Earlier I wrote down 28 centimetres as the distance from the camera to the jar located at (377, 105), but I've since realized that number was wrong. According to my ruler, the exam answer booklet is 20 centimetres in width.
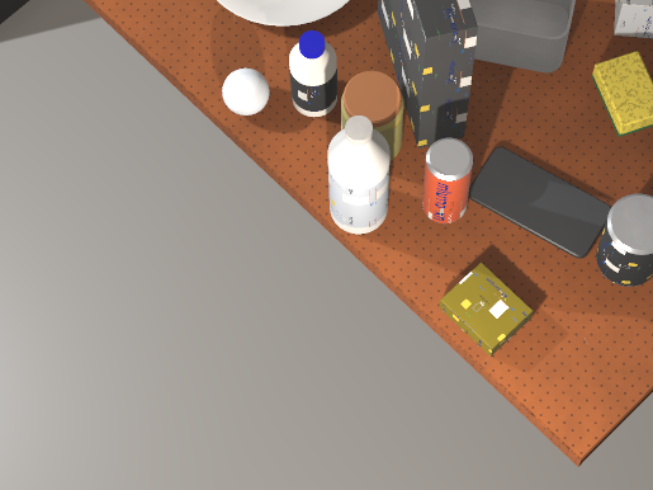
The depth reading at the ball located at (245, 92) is 216 centimetres.
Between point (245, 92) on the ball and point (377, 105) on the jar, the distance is 18 centimetres.
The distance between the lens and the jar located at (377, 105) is 207 centimetres.
